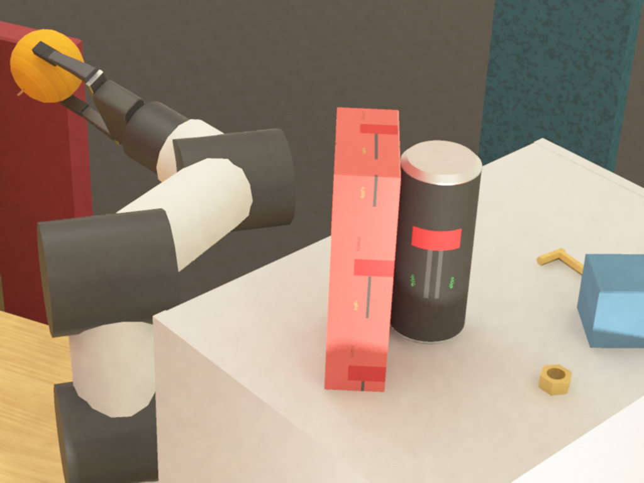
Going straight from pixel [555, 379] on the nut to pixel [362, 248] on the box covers 17 cm.
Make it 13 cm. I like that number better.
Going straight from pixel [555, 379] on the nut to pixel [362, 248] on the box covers 17 cm.
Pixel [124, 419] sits 126 cm from the camera.
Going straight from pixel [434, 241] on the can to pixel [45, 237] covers 42 cm.
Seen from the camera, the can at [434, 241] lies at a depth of 92 cm.
